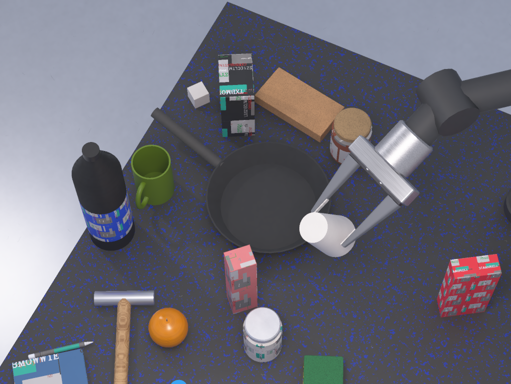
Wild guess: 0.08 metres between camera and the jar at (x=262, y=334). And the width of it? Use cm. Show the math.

Distance ≈ 202.1 cm
Edge pixels: (243, 334), (281, 334)
Apparent size = 281 − 243 = 38 px
Focal length ≈ 1150 px
Actual size = distance × apparent size / focal length = 202.1 × 38 / 1150 = 6.7 cm
